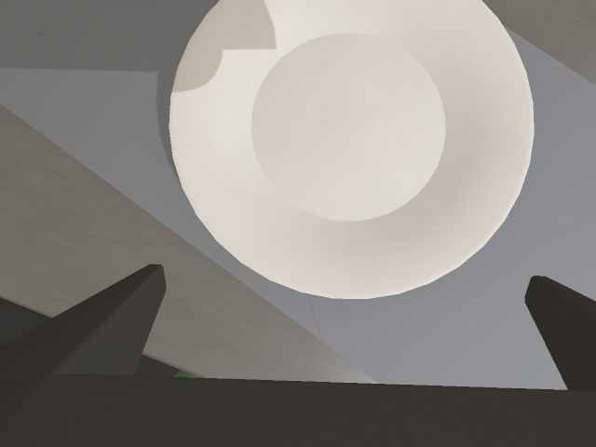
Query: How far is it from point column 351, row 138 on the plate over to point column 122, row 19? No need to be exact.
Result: About 0.17 meters, straight-line.
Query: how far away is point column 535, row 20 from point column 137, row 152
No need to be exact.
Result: Looks like 0.26 meters.
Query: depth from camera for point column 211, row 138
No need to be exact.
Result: I'd say 0.25 meters.
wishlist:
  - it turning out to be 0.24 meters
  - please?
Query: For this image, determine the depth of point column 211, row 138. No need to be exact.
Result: Estimated at 0.25 meters.
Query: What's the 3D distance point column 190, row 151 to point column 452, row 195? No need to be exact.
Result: I'd say 0.15 meters.
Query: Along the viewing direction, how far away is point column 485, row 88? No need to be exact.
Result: Approximately 0.25 meters.
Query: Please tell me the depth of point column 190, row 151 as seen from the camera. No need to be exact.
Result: Roughly 0.24 meters.
